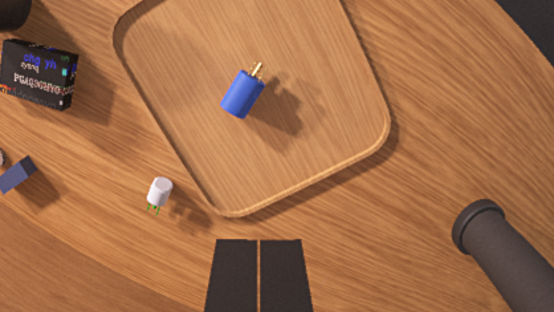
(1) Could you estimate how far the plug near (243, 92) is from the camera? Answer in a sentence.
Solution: The depth is 35.2 cm.
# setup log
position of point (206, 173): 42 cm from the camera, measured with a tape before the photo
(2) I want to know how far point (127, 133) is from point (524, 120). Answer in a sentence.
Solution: I get 53.5 cm.
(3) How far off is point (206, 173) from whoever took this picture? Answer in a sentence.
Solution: The depth is 42 cm.
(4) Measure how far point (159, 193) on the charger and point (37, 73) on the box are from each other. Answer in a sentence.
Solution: It comes to 20.8 cm.
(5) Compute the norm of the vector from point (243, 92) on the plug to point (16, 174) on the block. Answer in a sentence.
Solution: I get 33.2 cm.
